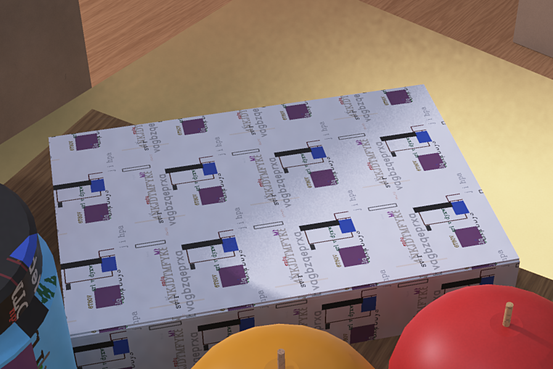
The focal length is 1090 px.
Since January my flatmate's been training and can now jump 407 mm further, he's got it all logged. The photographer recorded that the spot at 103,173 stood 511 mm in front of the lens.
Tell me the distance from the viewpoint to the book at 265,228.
about 481 mm
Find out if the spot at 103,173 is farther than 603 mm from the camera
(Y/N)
N
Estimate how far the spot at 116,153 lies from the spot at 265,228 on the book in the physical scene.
about 89 mm
